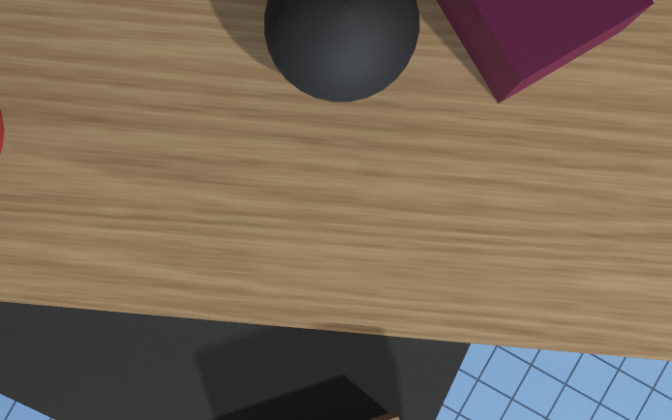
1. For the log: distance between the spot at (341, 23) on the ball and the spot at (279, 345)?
About 0.324 meters, straight-line.
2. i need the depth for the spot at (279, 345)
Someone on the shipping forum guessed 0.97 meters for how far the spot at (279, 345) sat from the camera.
Depth: 0.977 meters.
